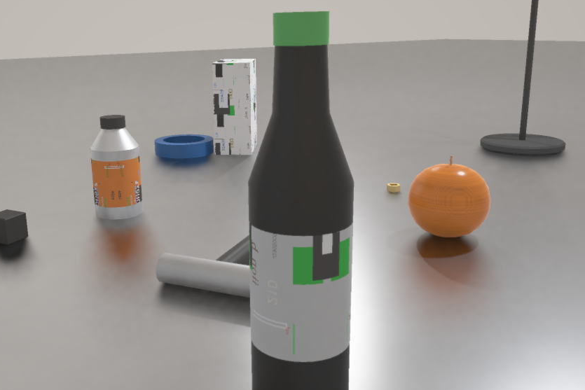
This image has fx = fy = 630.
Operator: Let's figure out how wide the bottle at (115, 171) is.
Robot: 5.6 cm
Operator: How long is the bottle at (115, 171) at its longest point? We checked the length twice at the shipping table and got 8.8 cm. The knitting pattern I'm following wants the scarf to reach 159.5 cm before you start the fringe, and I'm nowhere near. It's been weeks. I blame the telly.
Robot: 8.8 cm
